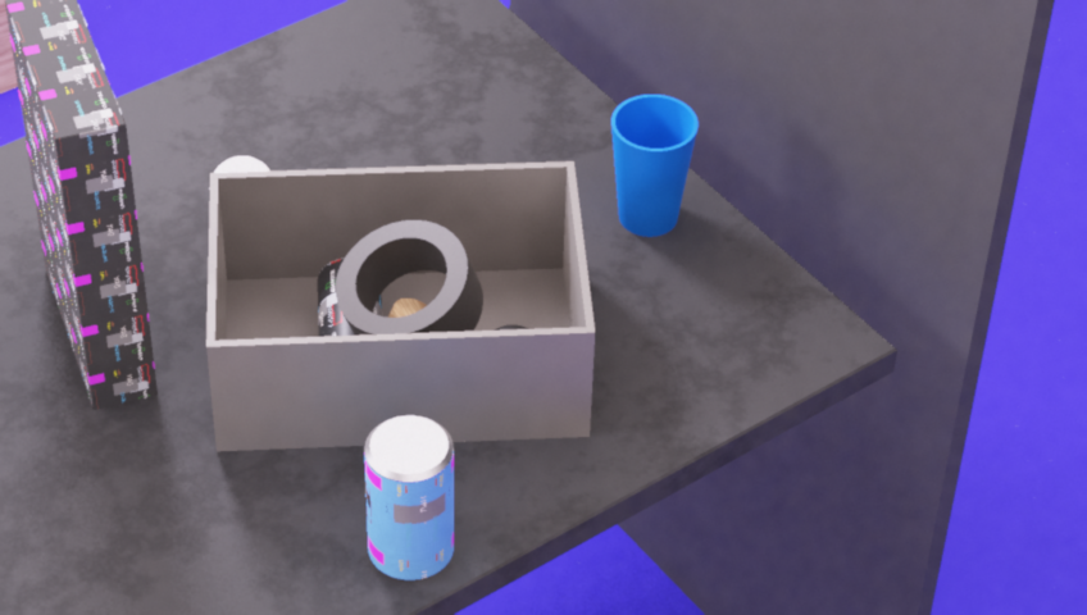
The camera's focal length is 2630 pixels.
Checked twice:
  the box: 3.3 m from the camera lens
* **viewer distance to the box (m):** 3.3
